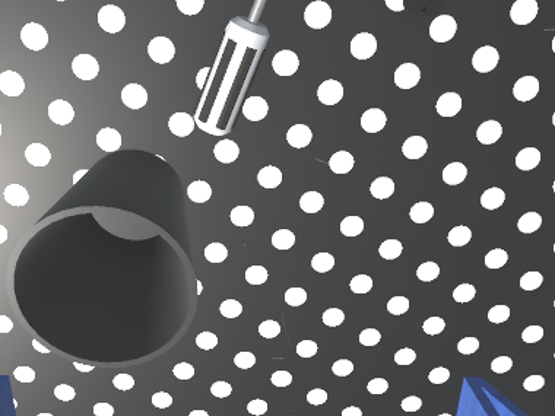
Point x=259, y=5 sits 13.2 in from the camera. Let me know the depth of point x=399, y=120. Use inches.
That's 15.1 in.
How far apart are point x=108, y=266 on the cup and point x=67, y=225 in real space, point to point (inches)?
1.4 in
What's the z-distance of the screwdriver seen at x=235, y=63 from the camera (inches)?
13.3 in from the camera.
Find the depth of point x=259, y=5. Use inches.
13.2 in from the camera.
